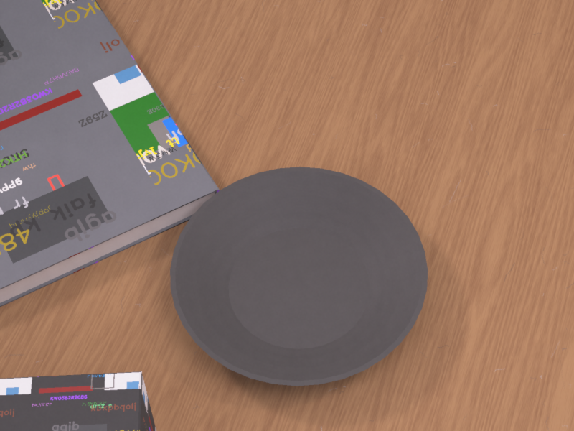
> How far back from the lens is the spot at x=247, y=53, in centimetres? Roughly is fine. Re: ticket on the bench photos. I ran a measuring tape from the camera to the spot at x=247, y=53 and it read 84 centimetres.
Using the given value, 84 centimetres.
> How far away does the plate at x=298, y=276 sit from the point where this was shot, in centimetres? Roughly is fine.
73 centimetres from the camera.
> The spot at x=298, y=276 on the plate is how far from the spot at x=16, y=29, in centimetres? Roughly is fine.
I get 27 centimetres.
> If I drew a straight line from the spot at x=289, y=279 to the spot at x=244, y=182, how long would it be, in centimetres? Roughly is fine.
It comes to 7 centimetres.
